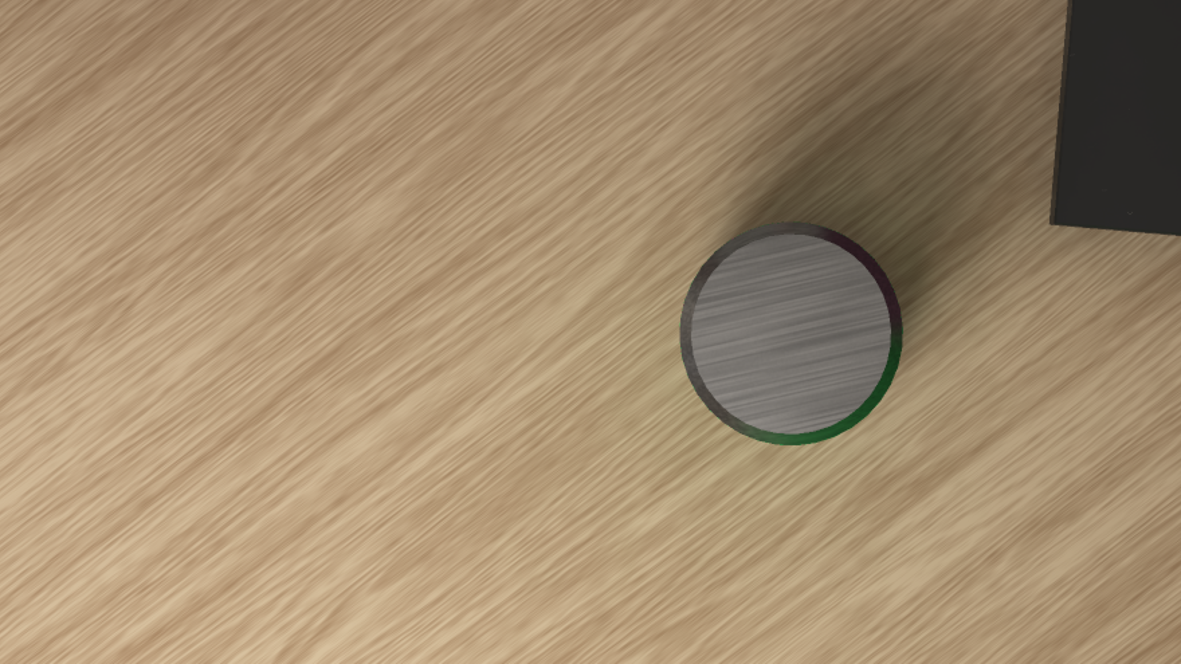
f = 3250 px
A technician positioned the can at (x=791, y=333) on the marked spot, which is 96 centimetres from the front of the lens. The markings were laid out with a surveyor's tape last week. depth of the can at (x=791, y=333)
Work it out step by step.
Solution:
Distance = 96.0 cm (given)
Answer: 96.0 cm
